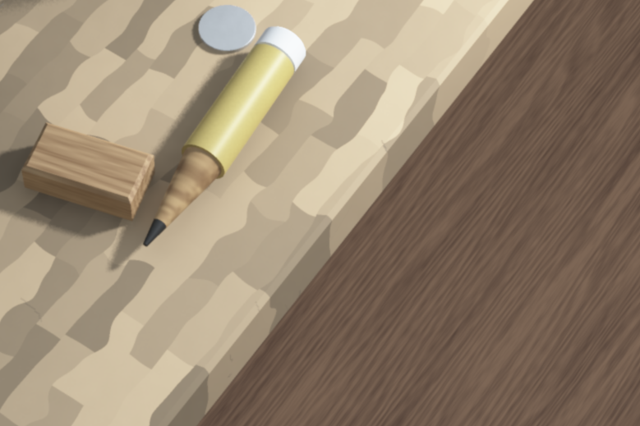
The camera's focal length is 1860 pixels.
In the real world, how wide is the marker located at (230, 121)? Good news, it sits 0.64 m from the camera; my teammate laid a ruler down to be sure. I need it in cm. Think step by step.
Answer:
Depth = 64.0 cm, as given
Endpoints: (198, 124), (238, 153)
Size in pixels = sqrt((238 - 198)^2 + (153 - 124)^2) = 49 px
Actual size = depth * size in pixels / focal length = 64.0 * 49 / 1860 = 1.7 cm
